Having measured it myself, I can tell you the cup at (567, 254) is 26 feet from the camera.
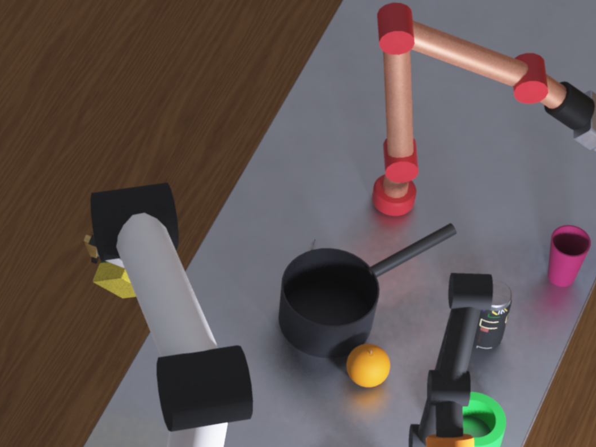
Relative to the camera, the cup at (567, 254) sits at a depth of 26 feet.
